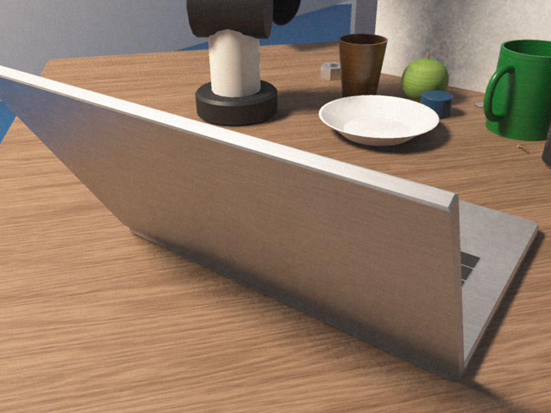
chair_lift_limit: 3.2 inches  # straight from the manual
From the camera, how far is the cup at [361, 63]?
~29.8 inches.

